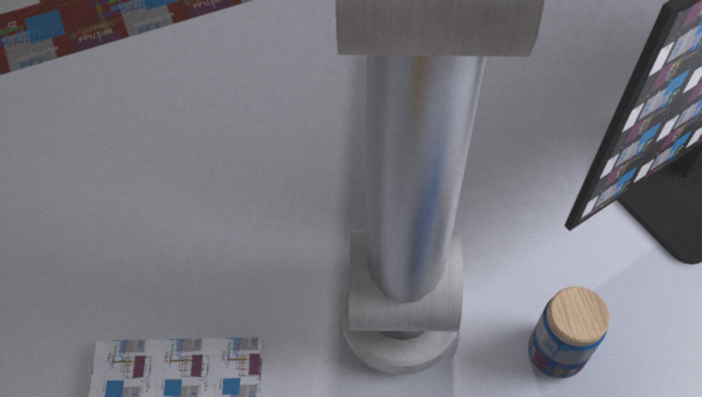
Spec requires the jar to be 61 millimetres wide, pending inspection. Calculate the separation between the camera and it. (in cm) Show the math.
Real span ≈ 6.1 cm
Edge pixels: (539, 318), (597, 346)
Span in pixels = sqrt((597 - 539)^2 + (346 - 318)^2) = 64 px
Focal length ≈ 820 px
Distance = focal length * real span / span in pixels = 820 * 6.1 / 64 = 78.2 cm
